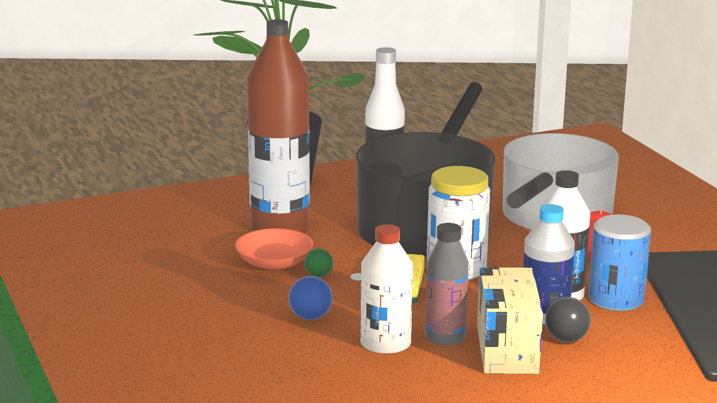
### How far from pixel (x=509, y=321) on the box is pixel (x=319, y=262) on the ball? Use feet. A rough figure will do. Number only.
1

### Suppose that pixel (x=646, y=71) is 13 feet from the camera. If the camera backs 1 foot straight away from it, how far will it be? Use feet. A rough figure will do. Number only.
14

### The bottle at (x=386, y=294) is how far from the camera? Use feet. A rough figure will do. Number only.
6

